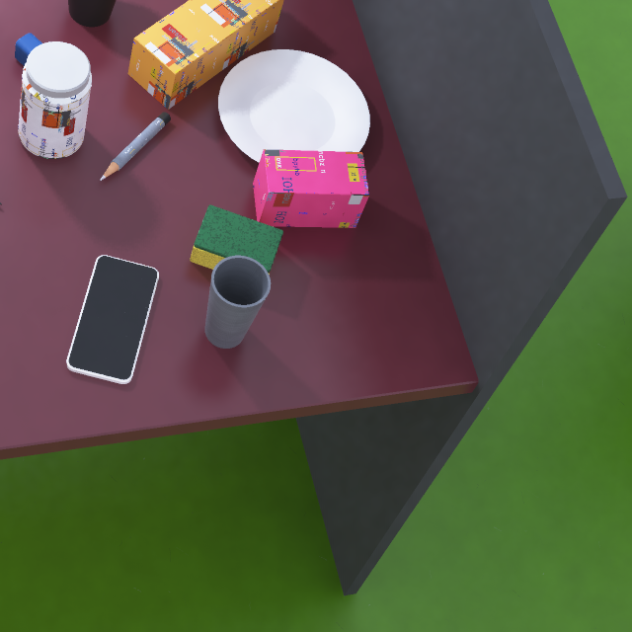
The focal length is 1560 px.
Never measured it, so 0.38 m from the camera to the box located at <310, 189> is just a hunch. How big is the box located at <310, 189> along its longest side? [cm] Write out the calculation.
Depth ≈ 183.5 cm
Edge pixels: (254, 187), (368, 190)
Span in pixels = √((368 − 254)² + (190 − 187)²) = 114 px
Physical span = depth × span in pixels ÷ focal length = 183.5 × 114 ÷ 1560 = 13.4 cm
